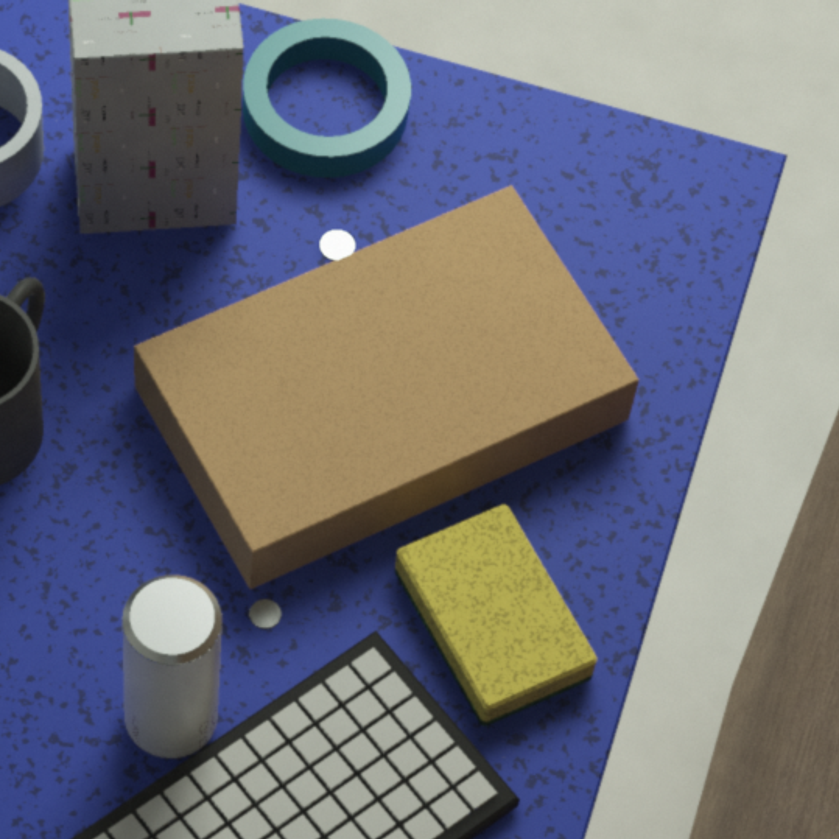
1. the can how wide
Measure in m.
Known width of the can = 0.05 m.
0.05
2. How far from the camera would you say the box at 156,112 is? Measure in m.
1.82
